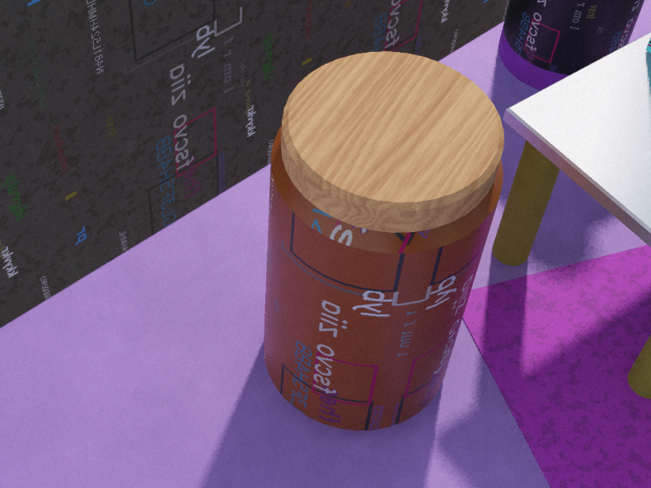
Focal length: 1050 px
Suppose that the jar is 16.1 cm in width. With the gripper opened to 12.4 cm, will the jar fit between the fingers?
no
